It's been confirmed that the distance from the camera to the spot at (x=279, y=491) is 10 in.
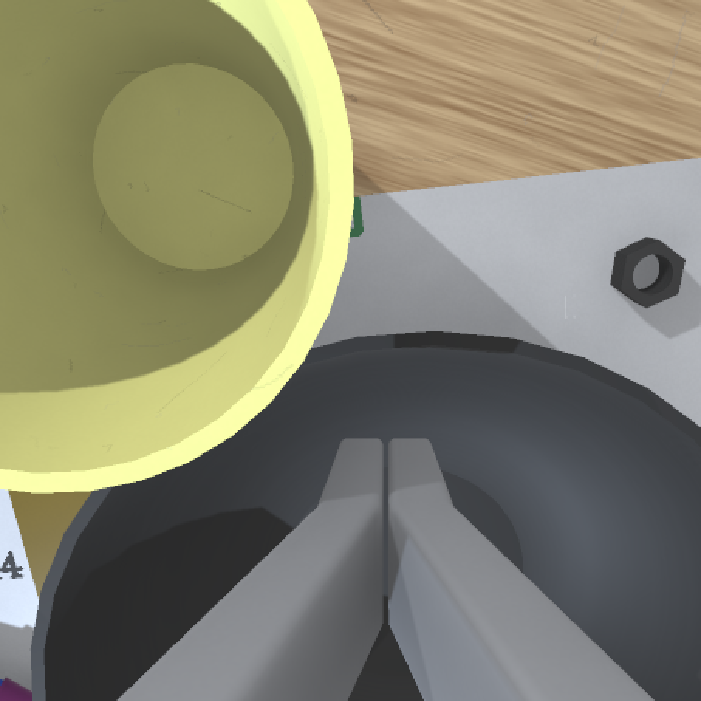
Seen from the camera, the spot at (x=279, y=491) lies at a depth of 10 in.
